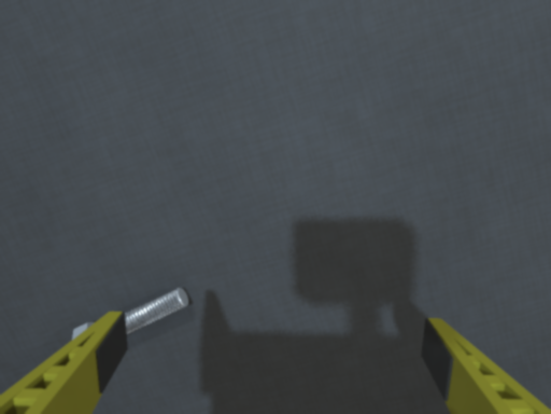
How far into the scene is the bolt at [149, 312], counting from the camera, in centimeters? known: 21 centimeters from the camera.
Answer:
The bolt at [149, 312] has a depth from the camera of 21 centimeters.
